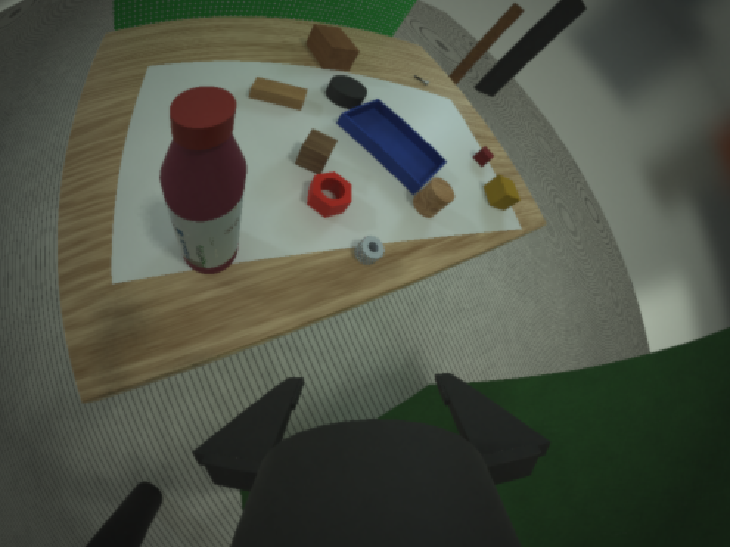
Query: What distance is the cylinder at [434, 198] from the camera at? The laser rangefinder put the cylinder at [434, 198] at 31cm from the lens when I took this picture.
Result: 31cm
